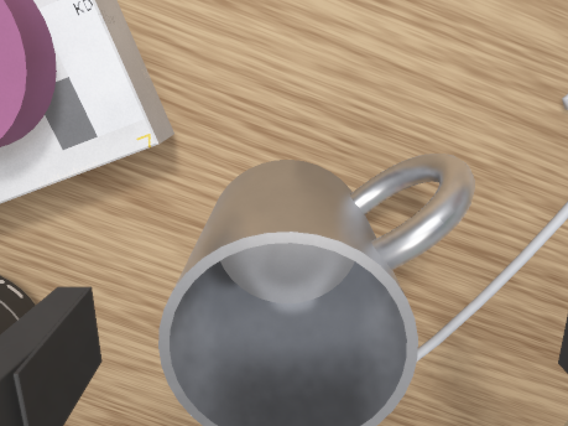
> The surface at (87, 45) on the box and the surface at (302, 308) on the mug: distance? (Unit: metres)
0.138
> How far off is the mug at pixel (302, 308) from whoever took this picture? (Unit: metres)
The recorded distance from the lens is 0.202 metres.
0.202
